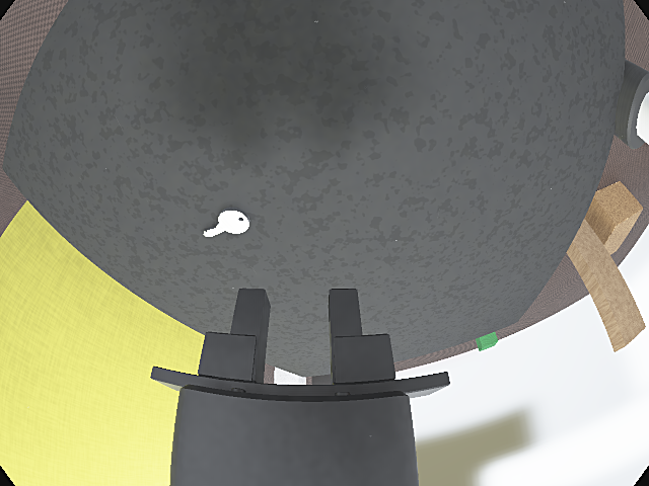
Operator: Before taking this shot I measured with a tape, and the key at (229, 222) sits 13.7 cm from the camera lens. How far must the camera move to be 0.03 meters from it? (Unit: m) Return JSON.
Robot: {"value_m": 0.107}
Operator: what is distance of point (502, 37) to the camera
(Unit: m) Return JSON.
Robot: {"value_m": 0.062}
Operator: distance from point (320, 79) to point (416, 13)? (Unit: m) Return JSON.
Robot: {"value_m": 0.05}
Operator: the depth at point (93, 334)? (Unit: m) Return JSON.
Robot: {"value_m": 0.282}
